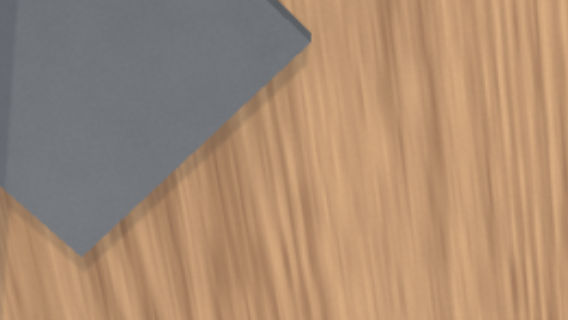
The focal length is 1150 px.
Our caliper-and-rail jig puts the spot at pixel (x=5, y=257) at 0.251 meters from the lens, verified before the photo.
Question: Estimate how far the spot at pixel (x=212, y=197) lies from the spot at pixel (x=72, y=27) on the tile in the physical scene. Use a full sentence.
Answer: Measured point to point, the spot at pixel (x=72, y=27) on the tile and the spot at pixel (x=212, y=197) are 0.047 meters apart.

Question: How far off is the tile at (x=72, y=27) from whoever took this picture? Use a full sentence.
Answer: The depth at the tile at (x=72, y=27) is 0.224 meters.

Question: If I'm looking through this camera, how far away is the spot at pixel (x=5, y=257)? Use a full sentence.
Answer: The depth at the spot at pixel (x=5, y=257) is 0.251 meters.

